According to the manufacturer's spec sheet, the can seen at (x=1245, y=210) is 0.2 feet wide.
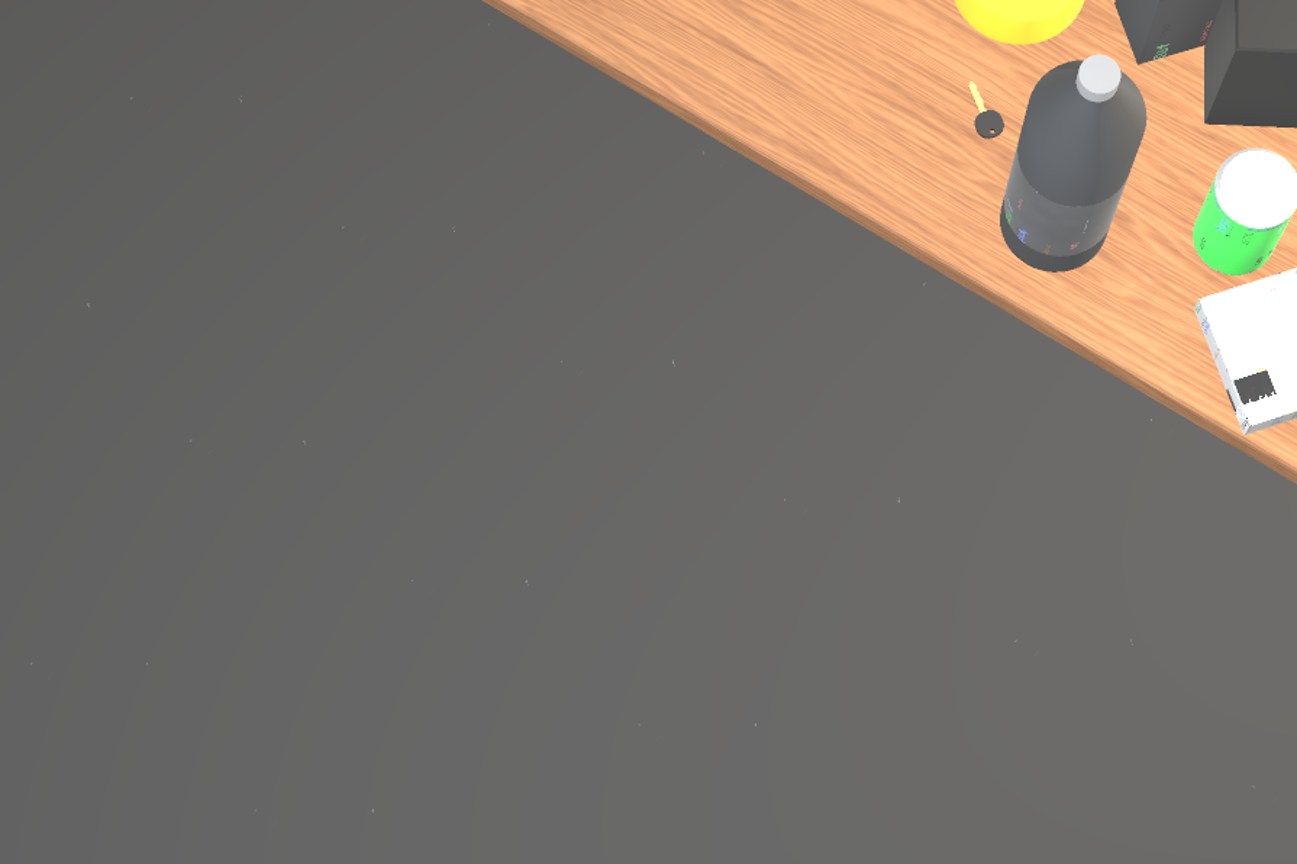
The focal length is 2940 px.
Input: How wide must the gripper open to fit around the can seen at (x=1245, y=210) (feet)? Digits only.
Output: 0.2
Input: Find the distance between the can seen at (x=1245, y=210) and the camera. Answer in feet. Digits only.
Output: 7.2
